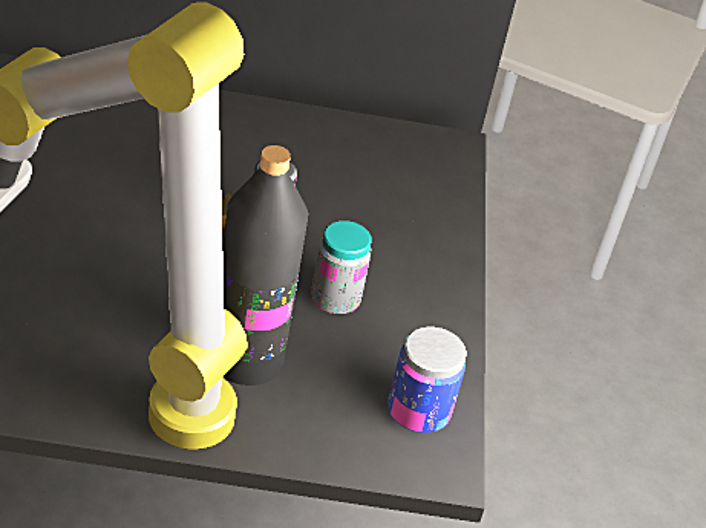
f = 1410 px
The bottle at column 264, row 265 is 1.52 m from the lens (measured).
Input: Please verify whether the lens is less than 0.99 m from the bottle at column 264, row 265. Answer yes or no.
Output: no
